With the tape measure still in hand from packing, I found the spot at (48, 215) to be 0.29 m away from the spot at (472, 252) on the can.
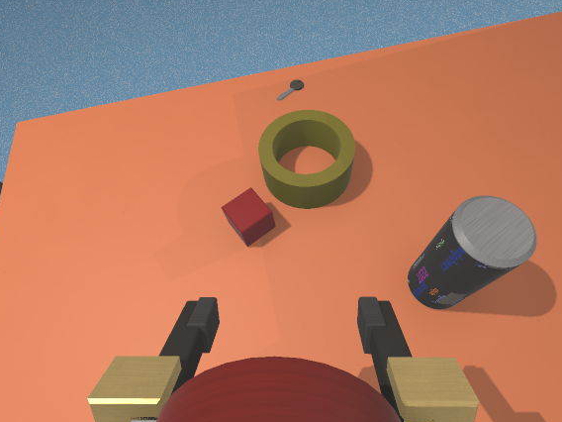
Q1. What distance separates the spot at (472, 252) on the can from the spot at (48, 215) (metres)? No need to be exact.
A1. 0.29 m

